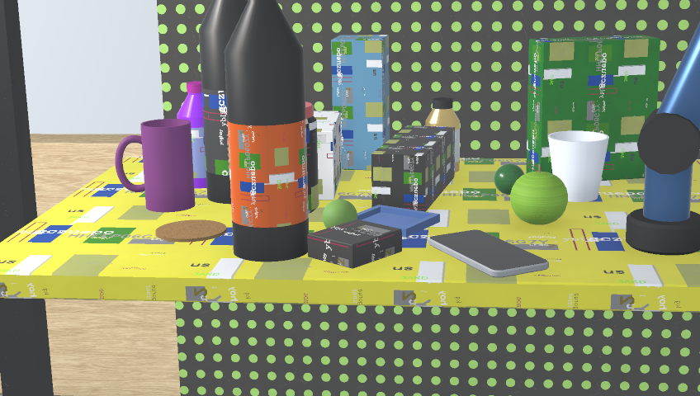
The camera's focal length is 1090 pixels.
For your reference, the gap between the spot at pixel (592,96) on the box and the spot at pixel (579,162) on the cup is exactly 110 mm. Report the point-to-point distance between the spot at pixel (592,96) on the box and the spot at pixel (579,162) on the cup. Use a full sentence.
From the spot at pixel (592,96) on the box to the spot at pixel (579,162) on the cup it is 110 mm.
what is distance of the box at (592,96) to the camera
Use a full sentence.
The distance between the lens and the box at (592,96) is 1156 mm.
